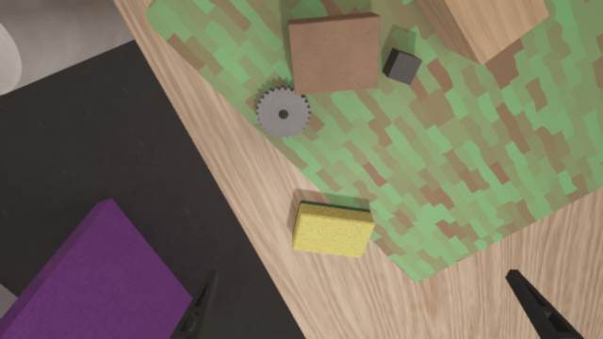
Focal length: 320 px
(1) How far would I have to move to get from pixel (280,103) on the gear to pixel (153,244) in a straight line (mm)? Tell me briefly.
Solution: Just about 1517 millimeters.
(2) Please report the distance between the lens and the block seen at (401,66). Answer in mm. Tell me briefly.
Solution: Approximately 304 millimeters.
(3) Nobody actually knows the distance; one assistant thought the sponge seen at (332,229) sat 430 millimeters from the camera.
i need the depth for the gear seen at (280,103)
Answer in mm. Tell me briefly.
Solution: Maybe 334 millimeters.
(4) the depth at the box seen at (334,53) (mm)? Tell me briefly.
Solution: Estimated at 285 millimeters.
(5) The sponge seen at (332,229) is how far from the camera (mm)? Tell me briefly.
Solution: The camera is 400 millimeters from the sponge seen at (332,229).
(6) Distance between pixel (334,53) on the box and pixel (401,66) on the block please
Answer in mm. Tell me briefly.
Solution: Close to 68 millimeters.
